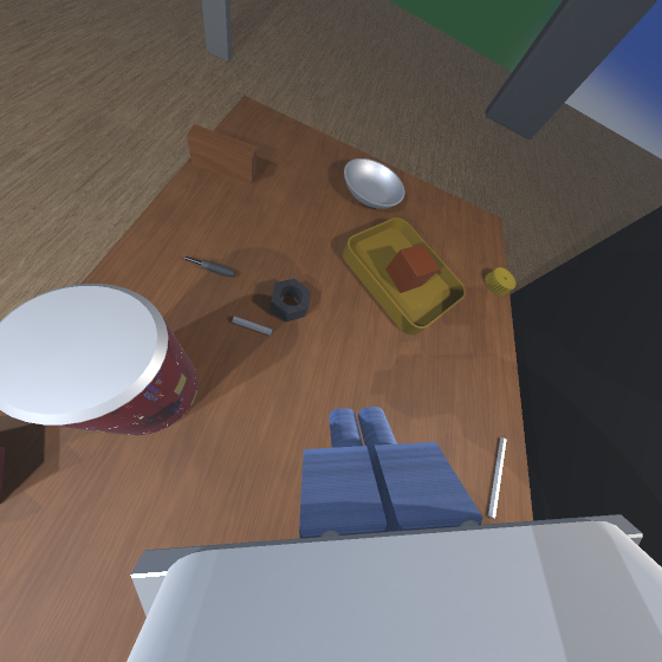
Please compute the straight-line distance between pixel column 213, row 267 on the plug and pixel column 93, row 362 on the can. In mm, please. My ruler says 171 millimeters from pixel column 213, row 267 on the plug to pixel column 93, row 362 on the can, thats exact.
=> 171
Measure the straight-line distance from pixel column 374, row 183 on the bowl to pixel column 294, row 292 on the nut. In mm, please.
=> 256
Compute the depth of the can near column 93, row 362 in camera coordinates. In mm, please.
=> 126
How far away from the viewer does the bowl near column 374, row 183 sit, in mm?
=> 420
